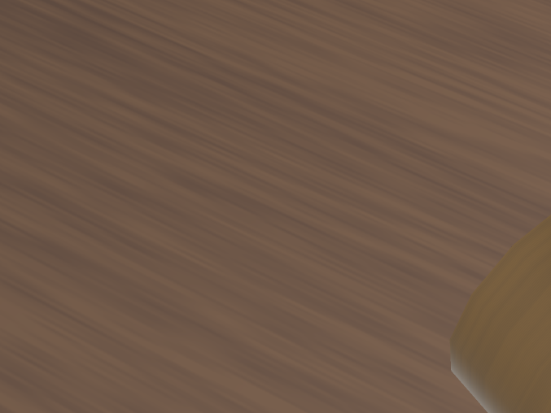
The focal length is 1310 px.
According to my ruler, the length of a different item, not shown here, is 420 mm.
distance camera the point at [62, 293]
552 mm.
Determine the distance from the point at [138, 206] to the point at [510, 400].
287 mm.
